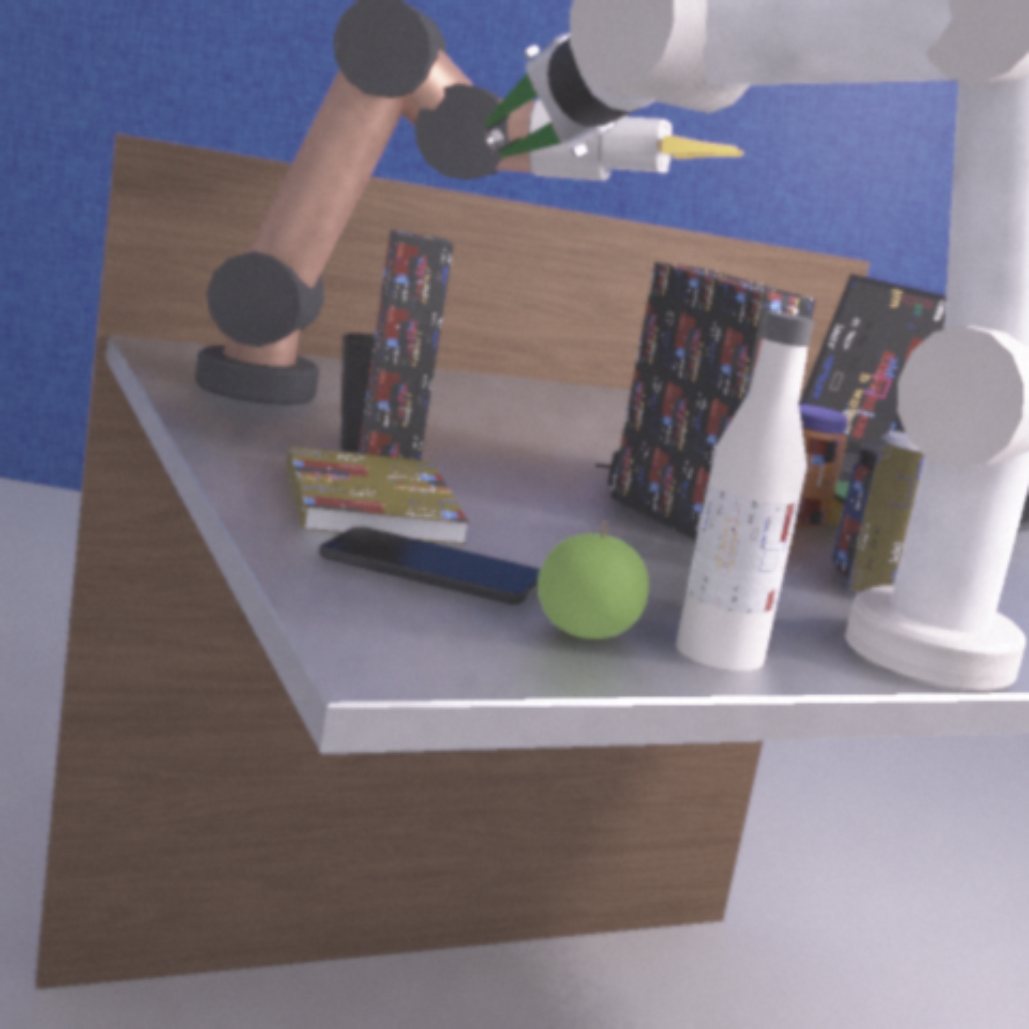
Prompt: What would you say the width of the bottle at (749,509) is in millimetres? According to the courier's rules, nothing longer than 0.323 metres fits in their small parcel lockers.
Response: About 58mm across.

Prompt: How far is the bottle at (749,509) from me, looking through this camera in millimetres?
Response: The camera is 920mm from the bottle at (749,509).

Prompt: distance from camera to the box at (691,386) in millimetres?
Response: That's 1246mm.

